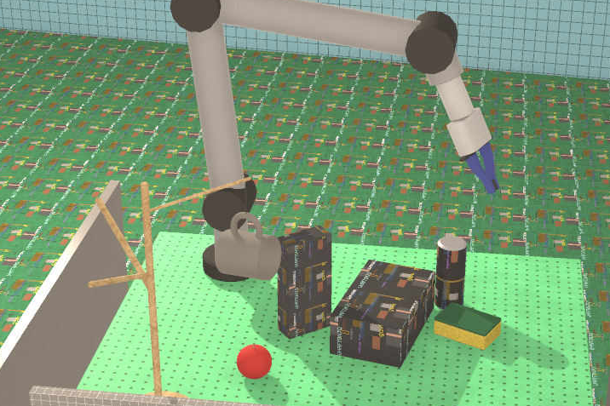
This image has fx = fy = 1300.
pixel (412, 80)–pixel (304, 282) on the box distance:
3 m.
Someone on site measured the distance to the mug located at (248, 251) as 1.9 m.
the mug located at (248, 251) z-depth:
1.9 m.
